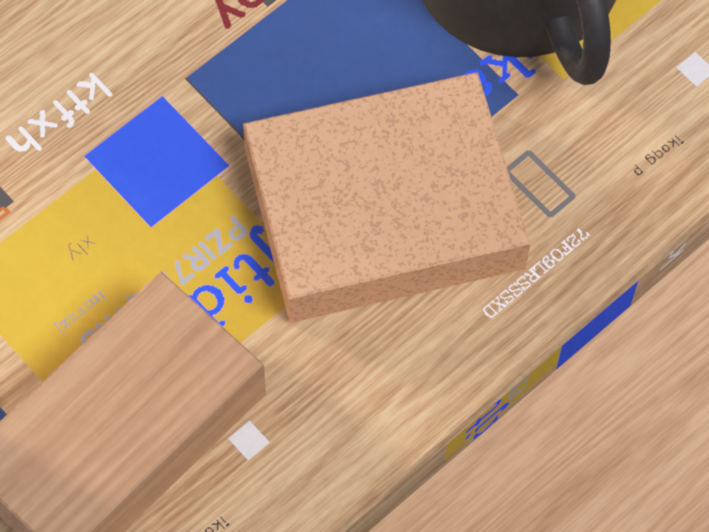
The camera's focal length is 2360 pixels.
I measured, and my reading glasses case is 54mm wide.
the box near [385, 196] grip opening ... 91mm
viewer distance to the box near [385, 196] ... 859mm
